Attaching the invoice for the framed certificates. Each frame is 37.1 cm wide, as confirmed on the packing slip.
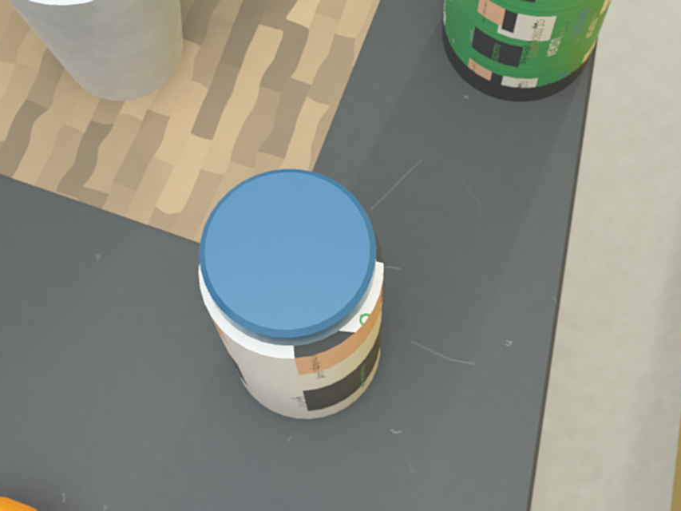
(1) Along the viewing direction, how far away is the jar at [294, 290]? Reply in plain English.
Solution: The jar at [294, 290] is at a depth of 38.4 cm.
